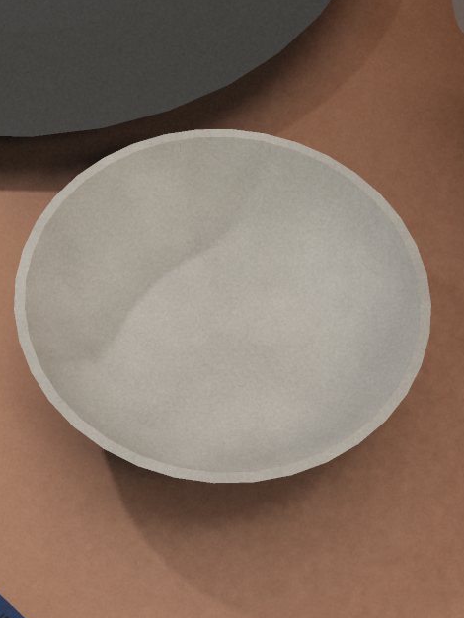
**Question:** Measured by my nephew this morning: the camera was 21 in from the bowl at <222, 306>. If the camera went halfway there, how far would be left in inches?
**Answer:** That would be 10.5 in.

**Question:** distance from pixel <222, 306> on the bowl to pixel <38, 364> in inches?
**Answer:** I get 3.2 in.

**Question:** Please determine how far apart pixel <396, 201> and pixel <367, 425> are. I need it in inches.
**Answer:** I get 4.9 in.

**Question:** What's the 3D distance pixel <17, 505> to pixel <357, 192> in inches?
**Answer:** Straight line: 6.6 in.

